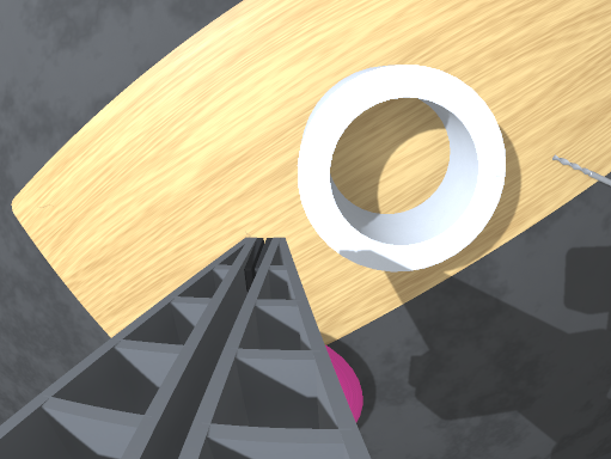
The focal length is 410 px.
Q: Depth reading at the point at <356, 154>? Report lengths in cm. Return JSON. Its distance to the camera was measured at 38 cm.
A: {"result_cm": 38}
